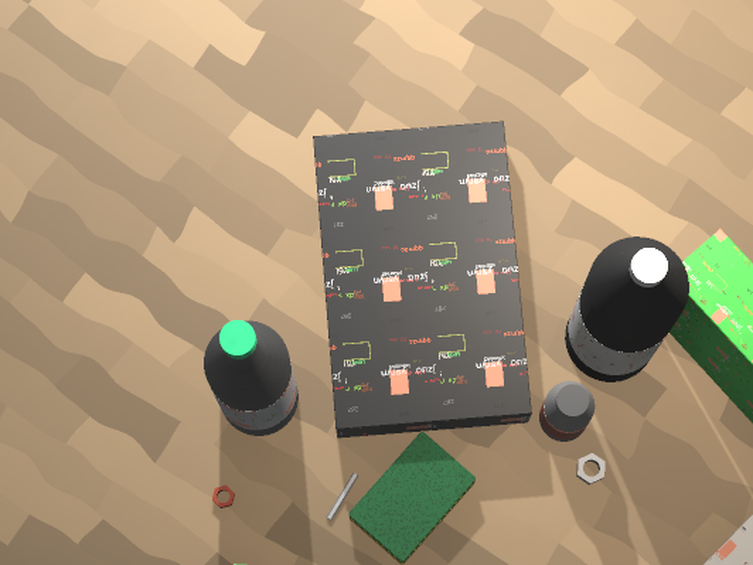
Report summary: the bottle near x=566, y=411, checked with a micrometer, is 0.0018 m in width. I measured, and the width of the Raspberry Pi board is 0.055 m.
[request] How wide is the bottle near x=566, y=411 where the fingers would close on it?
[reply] It looks closer to 0.04 m, so I'd double-check that 0.0018 m.
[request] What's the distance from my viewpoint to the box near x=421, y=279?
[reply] It's roughly 1.98 m from the lens.
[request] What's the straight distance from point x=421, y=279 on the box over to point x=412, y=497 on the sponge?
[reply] Somewhere around 0.21 m.
